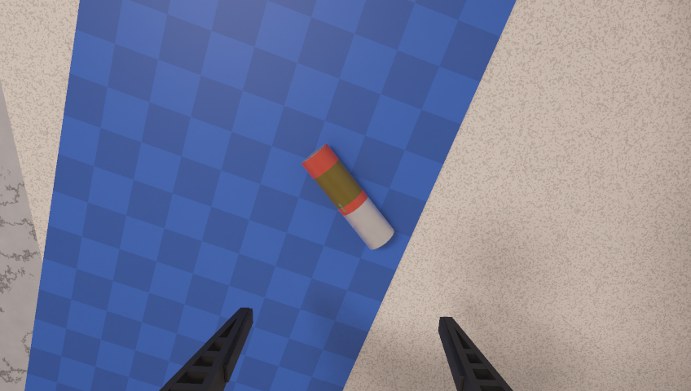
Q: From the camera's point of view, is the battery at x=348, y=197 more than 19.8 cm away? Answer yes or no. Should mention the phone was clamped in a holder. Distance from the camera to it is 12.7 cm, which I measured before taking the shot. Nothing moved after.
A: no
